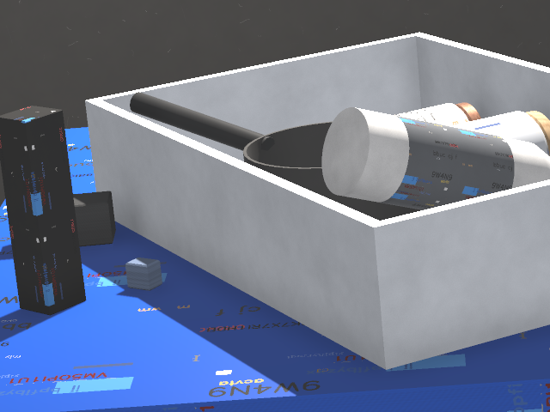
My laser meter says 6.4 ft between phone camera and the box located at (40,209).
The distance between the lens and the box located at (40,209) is 6.4 ft.
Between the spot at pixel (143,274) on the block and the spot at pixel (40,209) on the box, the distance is 0.4 ft.
